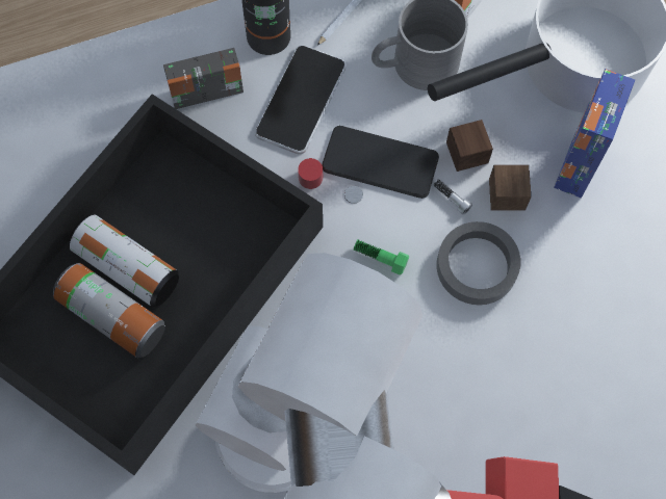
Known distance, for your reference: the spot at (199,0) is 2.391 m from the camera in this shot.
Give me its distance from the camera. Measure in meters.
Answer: 2.391 metres.
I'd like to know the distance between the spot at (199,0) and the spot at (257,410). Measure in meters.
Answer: 1.626 metres.
